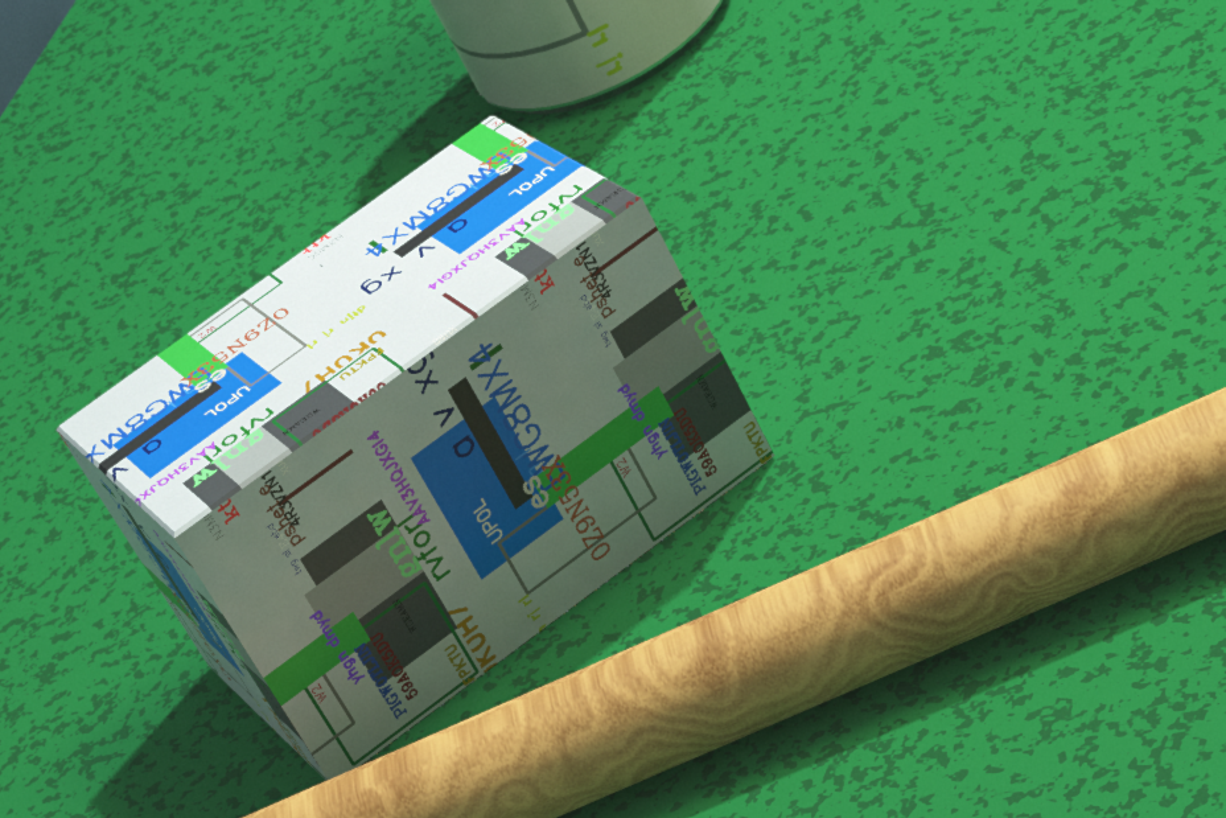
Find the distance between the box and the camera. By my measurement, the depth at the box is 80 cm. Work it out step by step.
Distance from the camera = 80.0 cm (from the question)
Answer: 80.0 cm
